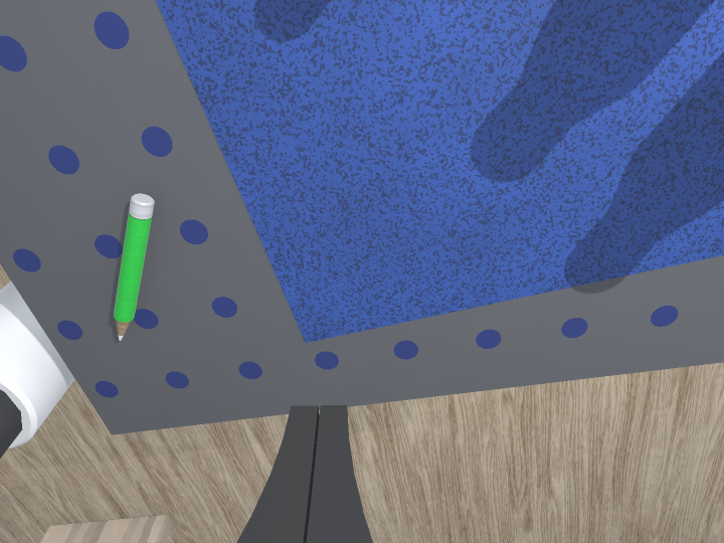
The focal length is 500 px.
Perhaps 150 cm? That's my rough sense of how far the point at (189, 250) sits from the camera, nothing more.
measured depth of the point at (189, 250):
30.3 cm
